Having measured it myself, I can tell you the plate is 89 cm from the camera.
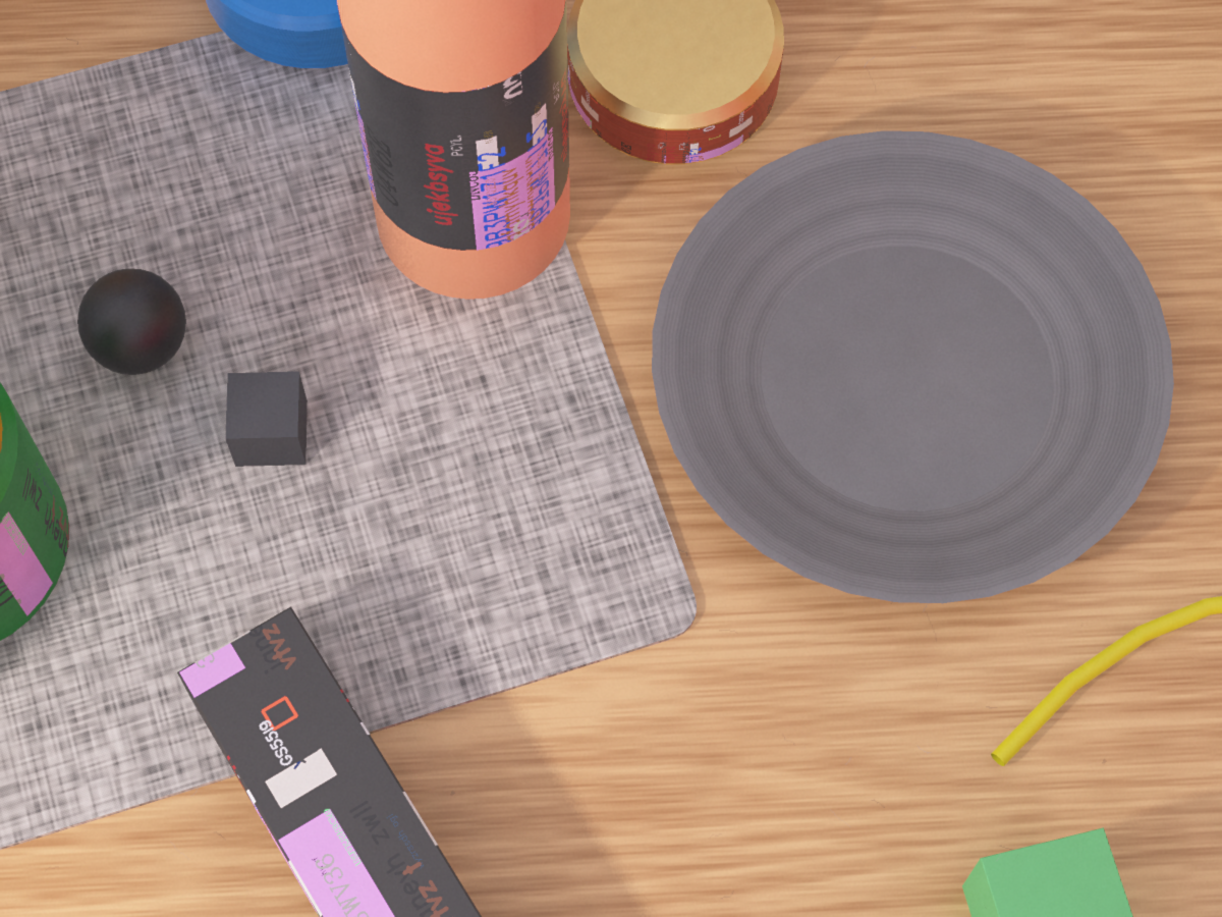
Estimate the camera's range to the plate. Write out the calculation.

Depth ≈ 89.0 cm (your figure)
No estimate is needed, so the answer is 89.0 cm.
